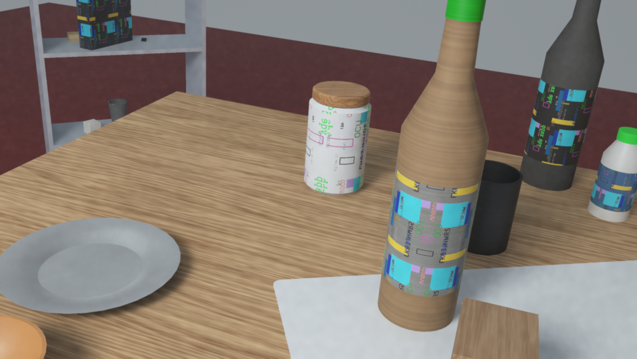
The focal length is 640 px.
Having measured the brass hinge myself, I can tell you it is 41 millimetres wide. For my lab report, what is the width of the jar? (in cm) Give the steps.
Depth ≈ 82.8 cm
Endpoints: (307, 135), (367, 141)
Apparent span = √((367 - 307)² + (141 - 135)²) = 60 px
Real span = depth × apparent span / focal length = 82.8 × 60 / 640 = 7.8 cm
